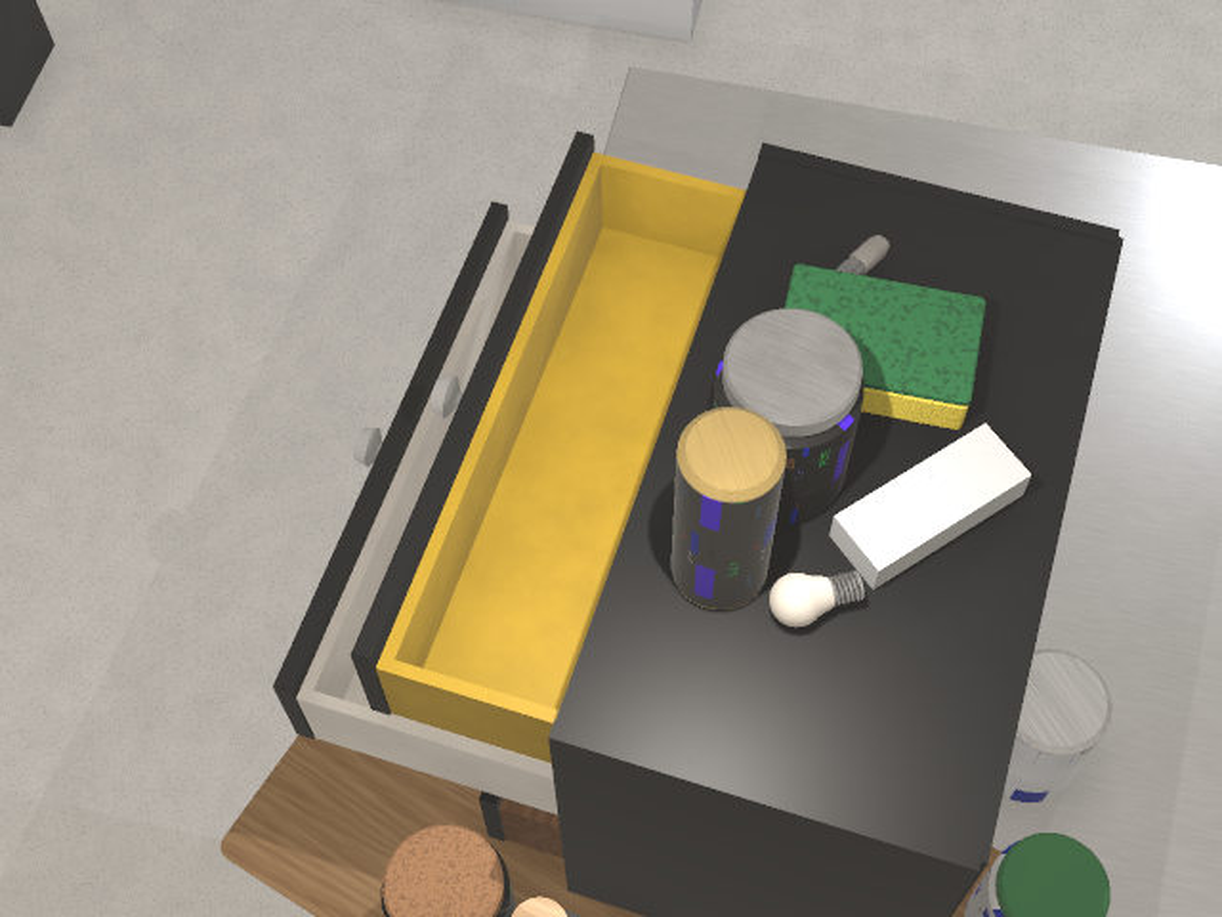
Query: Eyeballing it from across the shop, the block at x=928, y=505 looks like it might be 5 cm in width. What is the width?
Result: about 4.4 cm
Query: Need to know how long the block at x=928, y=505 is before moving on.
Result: about 11.1 cm
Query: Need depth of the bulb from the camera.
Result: about 87.8 cm
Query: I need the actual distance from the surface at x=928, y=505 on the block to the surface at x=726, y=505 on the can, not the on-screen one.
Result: about 16.5 cm
